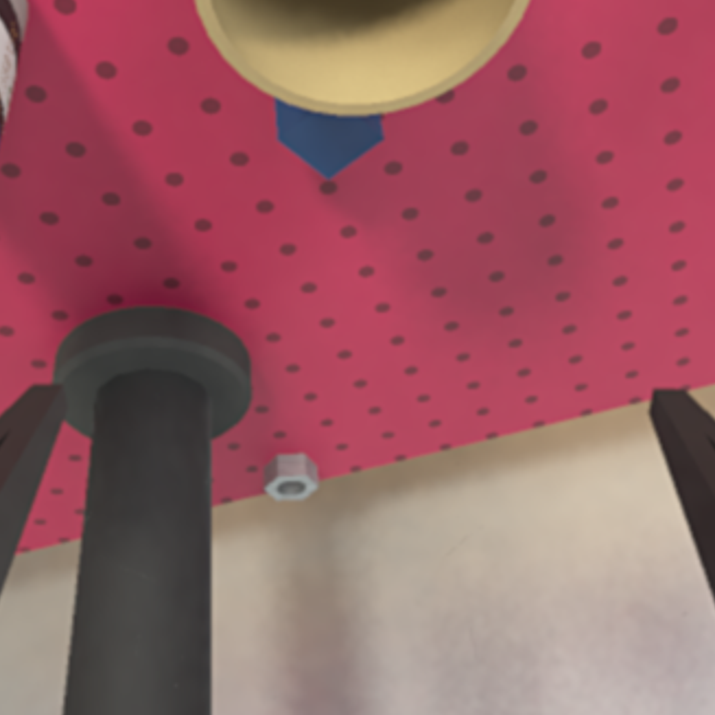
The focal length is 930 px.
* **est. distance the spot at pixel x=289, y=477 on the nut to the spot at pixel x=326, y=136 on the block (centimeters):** 24.2
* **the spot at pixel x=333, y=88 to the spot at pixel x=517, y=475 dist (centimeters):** 48.6
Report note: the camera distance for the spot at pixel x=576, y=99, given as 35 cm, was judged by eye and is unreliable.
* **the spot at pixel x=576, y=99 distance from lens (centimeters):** 33.2
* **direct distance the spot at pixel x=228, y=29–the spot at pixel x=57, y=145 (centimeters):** 15.3
